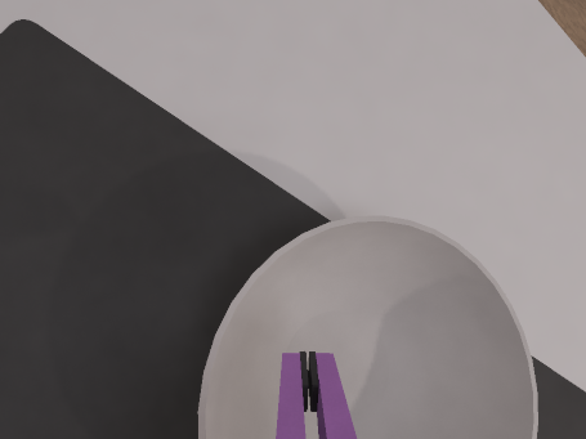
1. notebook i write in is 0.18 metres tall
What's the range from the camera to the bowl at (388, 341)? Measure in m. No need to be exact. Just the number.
0.25
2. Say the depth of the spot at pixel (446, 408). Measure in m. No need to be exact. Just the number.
0.23
